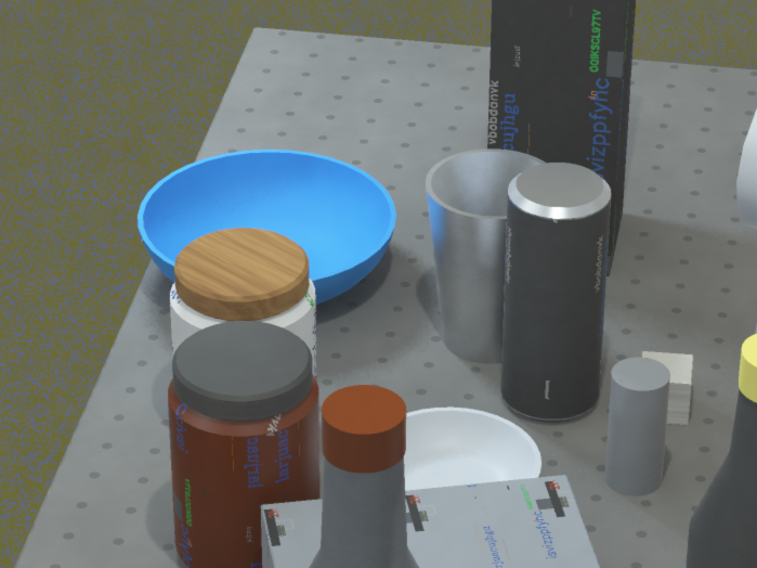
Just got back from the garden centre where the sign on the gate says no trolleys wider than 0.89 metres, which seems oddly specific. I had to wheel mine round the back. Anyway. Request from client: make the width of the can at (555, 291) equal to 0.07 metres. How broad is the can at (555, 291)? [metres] Probably around 0.05 metres.
